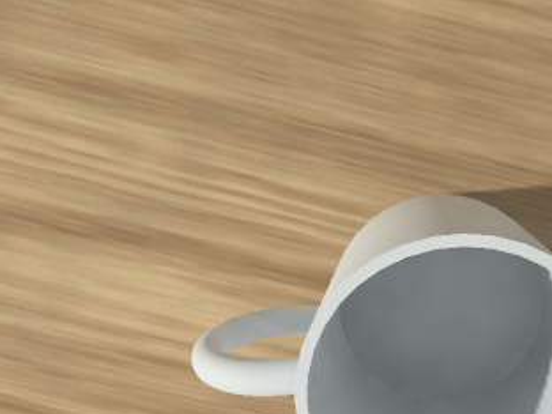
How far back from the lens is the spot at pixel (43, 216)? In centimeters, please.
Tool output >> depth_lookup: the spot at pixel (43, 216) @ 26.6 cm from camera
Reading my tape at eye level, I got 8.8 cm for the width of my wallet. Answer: 26.6 cm
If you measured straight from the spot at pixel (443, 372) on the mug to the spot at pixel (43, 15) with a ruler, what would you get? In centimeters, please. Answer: 19.7 cm
